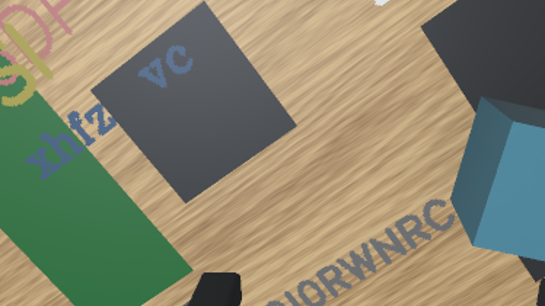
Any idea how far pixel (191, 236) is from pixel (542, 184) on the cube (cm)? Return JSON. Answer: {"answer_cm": 12.9}
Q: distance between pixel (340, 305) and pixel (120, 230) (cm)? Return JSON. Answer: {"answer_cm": 9}
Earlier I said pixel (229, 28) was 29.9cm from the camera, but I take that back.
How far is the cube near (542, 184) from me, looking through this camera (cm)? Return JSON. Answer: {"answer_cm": 15}
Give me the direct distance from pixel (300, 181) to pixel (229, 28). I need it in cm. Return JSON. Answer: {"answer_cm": 6}
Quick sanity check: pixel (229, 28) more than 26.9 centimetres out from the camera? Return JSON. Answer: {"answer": false}
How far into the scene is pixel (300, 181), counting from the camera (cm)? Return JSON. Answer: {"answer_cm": 20.2}
